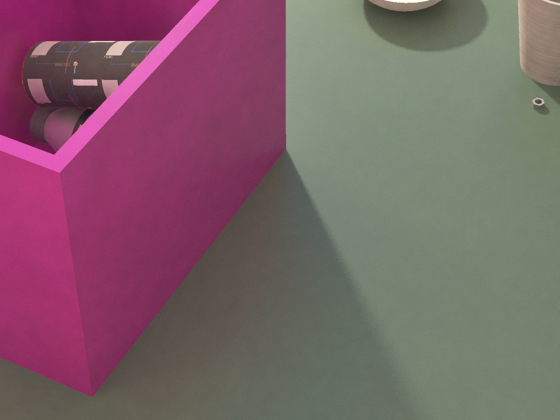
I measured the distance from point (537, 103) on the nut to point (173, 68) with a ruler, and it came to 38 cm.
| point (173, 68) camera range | 92.7 cm. |
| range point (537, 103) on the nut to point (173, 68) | 38 cm. |
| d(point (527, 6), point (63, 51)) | 36.5 cm. |
